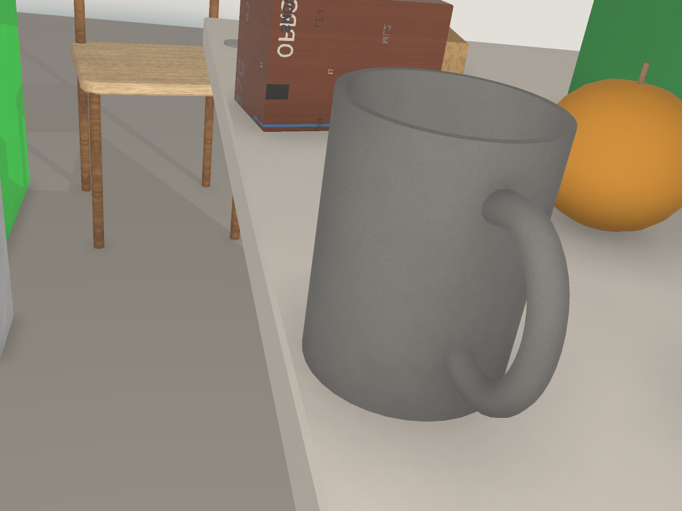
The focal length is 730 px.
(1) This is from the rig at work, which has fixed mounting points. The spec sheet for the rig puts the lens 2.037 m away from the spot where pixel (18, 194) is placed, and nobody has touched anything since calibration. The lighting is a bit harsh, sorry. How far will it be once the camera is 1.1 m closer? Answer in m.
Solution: Going by the figure you gave, it's 0.937 m.
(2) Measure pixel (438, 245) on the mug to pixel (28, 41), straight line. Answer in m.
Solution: I get 3.947 m.
